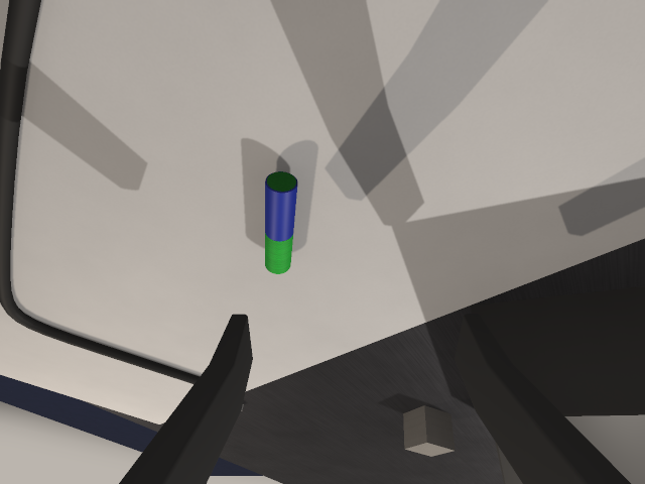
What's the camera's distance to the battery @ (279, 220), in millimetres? Approximately 131 millimeters
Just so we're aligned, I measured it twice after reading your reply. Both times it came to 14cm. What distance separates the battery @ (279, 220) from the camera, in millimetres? 140 millimeters
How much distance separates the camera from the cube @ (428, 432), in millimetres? Approximately 284 millimeters
